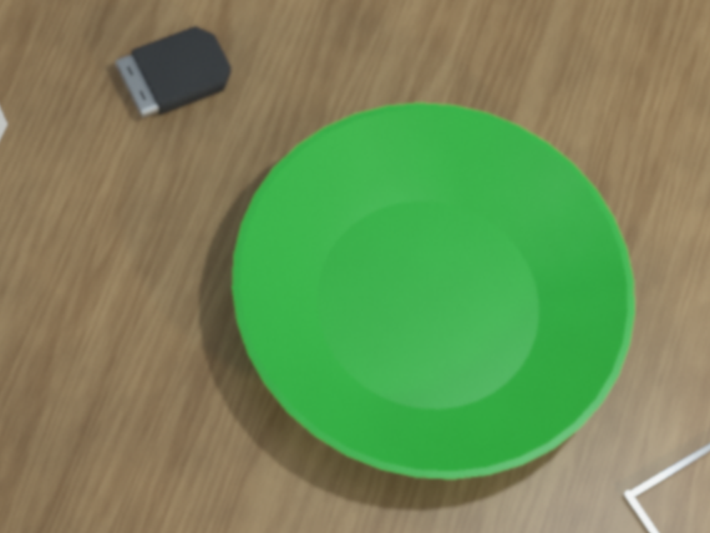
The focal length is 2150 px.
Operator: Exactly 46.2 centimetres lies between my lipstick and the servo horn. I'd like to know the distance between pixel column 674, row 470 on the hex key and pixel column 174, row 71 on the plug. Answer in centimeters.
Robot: about 27 centimetres
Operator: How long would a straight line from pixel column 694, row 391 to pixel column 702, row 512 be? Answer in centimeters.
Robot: about 5.2 centimetres
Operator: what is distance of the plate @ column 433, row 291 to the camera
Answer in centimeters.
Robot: about 90.1 centimetres
